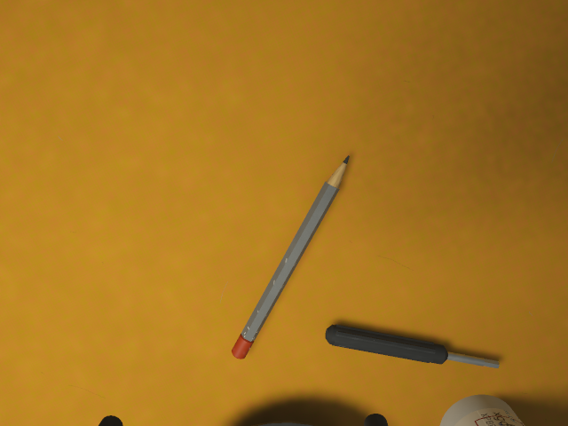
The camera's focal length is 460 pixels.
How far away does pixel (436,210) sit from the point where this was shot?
11.3 inches
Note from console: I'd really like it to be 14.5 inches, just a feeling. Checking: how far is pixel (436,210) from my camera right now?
11.3 inches
